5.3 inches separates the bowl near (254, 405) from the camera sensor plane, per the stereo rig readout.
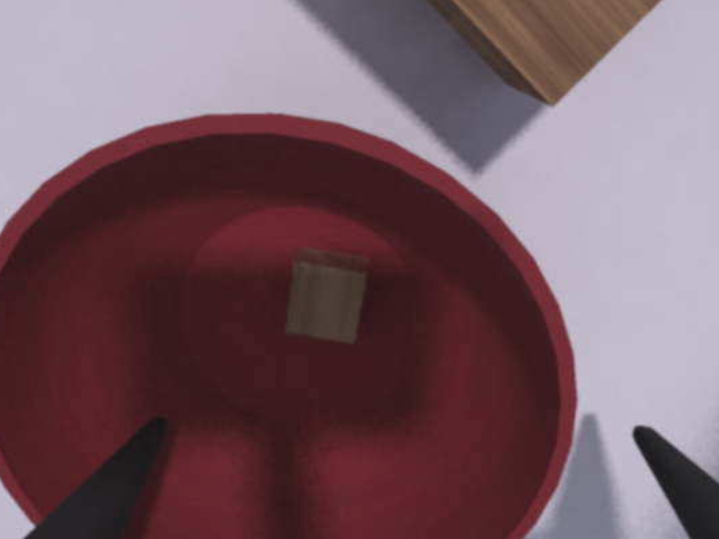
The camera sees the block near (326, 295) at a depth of 4.5 inches.
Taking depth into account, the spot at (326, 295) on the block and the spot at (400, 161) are 1.7 inches apart.
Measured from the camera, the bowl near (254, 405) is 5.3 inches away.
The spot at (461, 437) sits 4.7 inches from the camera.
